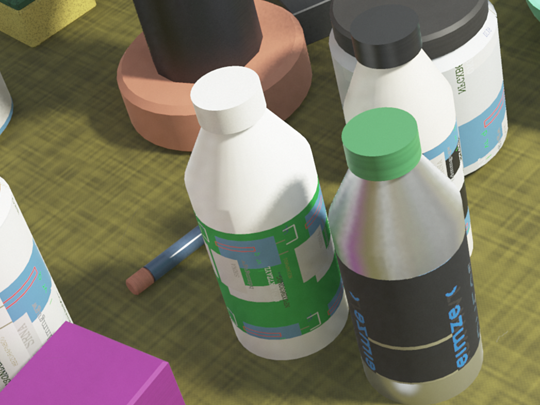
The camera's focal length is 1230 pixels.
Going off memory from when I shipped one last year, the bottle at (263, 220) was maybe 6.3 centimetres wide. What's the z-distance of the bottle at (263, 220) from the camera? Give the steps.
True span ≈ 5.7 cm
Endpoints: (199, 228), (322, 197)
Span in the image = sqrt((322 - 199)^2 + (228 - 197)^2) = 127 px
Depth = focal length * true span / span in the image = 1230 * 5.7 / 127 = 55.2 cm
